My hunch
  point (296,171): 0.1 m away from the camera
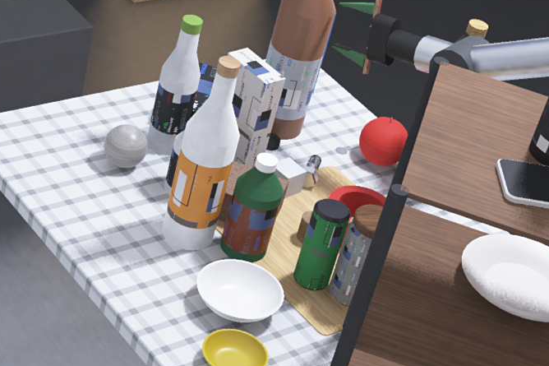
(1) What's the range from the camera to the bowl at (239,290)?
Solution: About 2.02 m
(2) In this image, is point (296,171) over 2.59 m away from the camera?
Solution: No
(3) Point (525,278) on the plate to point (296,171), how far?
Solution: About 0.52 m
